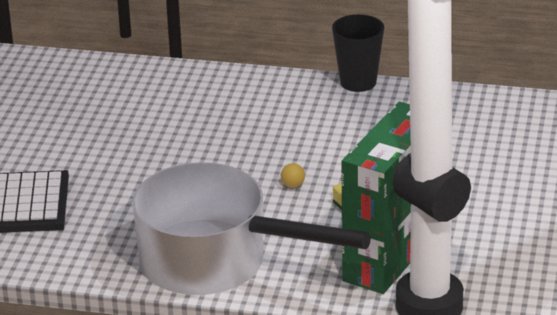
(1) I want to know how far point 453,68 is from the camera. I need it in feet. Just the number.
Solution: 15
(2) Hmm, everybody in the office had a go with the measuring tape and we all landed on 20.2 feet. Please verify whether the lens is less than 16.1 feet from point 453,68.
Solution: No.
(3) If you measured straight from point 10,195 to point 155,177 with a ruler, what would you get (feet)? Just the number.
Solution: 1
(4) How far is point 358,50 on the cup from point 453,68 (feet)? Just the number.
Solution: 7.6
